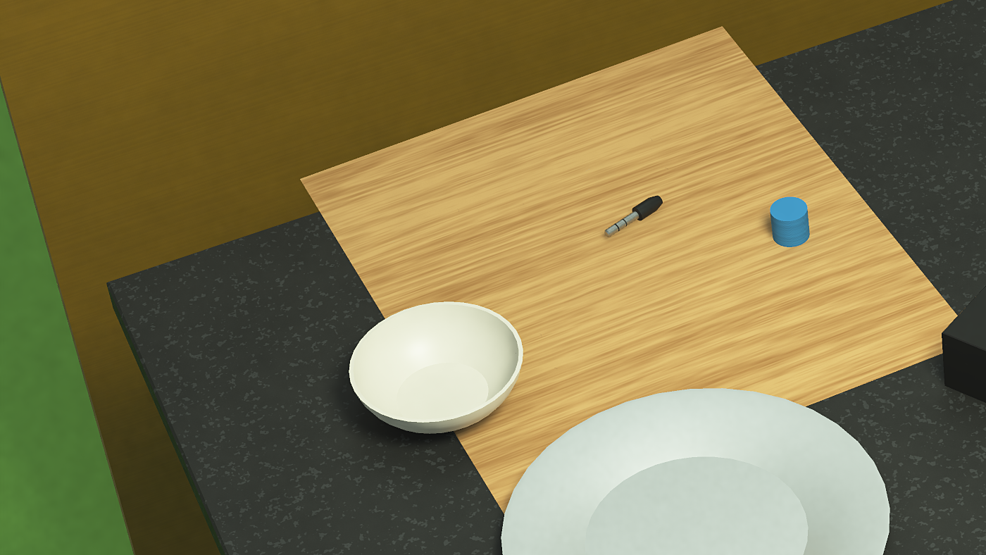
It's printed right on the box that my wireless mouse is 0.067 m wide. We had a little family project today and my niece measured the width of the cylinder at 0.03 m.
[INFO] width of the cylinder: 0.03 m
